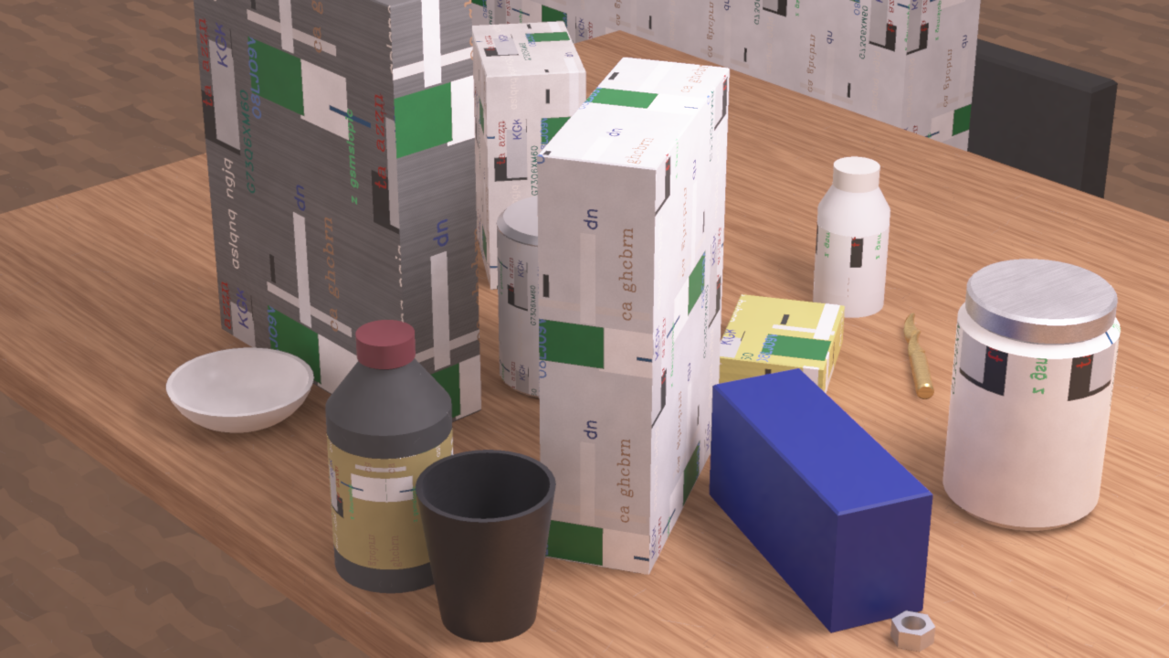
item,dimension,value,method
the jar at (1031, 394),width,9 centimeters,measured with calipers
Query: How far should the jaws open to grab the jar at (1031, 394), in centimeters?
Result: 9cm
